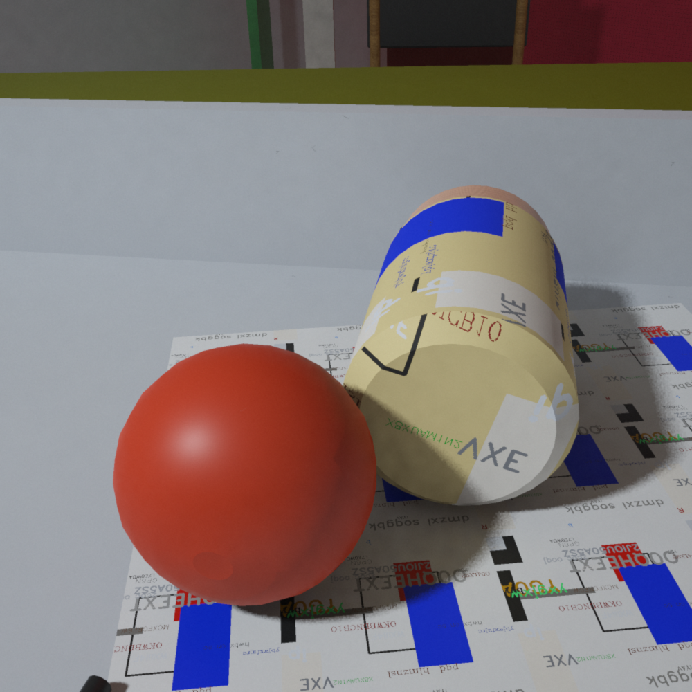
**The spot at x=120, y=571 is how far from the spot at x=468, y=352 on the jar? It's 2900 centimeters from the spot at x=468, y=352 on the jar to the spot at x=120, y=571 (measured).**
Roughly 10.9 centimeters. The 2900 centimeters figure must have the wrong number or unit.

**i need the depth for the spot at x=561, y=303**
23.8 centimeters

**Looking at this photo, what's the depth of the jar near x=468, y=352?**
20 centimeters

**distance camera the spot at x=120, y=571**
21.5 centimeters

